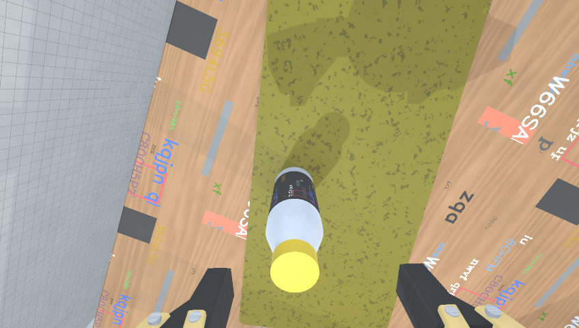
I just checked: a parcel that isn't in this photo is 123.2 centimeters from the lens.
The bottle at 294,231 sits 16.7 centimeters from the camera.
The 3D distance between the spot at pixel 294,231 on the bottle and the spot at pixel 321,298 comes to 22 centimeters.
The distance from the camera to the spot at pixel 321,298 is 33.5 centimeters.
